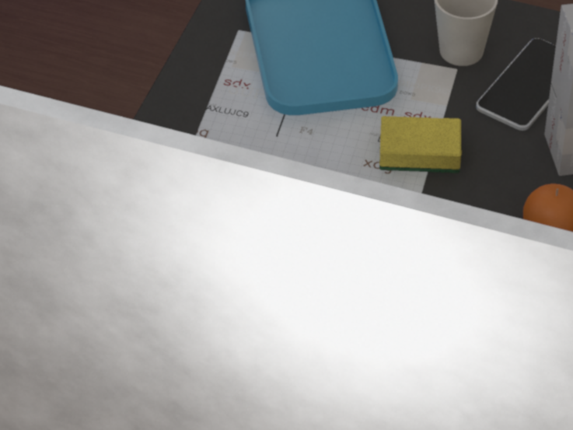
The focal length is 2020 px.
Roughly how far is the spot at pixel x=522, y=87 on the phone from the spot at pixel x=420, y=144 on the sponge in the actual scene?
19 cm
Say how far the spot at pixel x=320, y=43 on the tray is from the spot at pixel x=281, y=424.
78 cm
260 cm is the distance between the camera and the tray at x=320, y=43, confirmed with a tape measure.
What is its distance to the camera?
260 cm
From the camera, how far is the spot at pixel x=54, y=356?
201 cm
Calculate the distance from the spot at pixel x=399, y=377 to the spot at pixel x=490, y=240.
23 cm
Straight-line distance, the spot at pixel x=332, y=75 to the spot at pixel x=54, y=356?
70 cm
